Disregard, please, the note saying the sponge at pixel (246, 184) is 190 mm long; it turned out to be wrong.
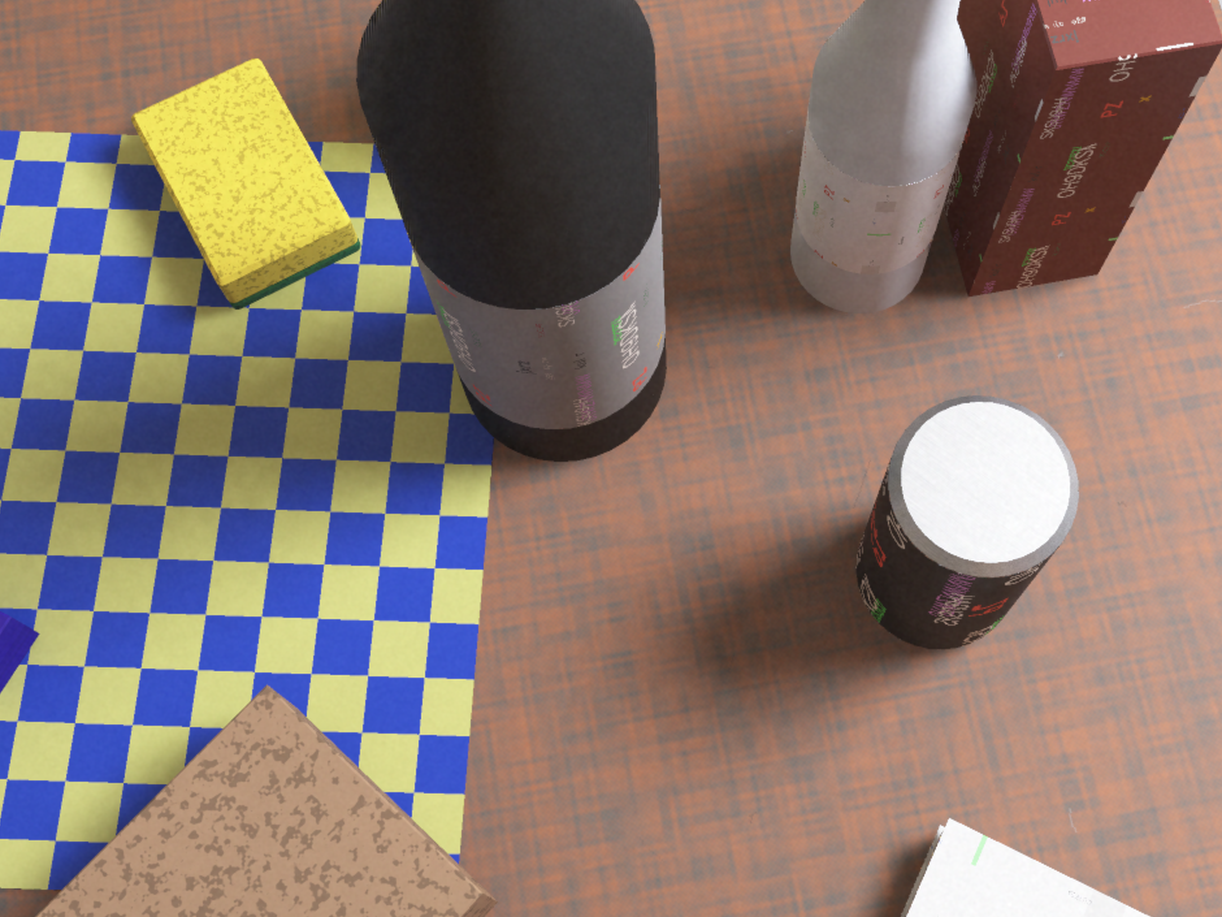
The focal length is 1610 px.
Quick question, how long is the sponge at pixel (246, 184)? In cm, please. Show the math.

Depth ≈ 69.9 cm
Edges: (195, 84), (298, 280)
Apparent span = sqrt((298 - 195)^2 + (280 - 84)^2) = 221 px
Real span = depth * apparent span / focal length = 69.9 * 221 / 1610 = 9.6 cm
